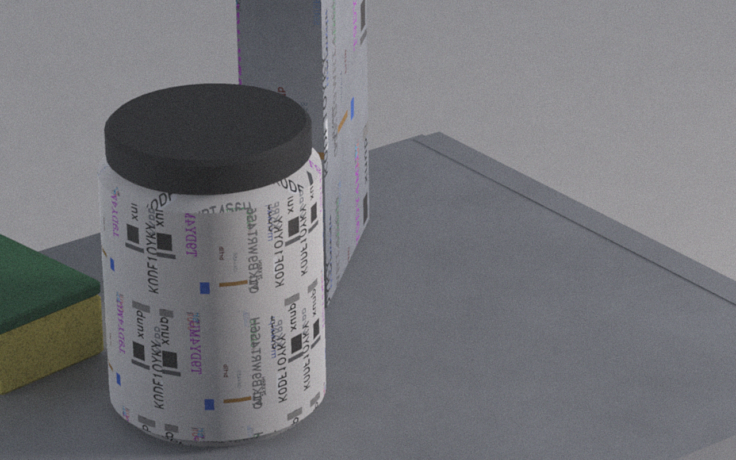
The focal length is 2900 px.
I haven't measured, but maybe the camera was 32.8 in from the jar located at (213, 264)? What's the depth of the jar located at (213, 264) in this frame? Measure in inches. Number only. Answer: 44.3
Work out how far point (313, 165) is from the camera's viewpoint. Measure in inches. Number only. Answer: 45.3
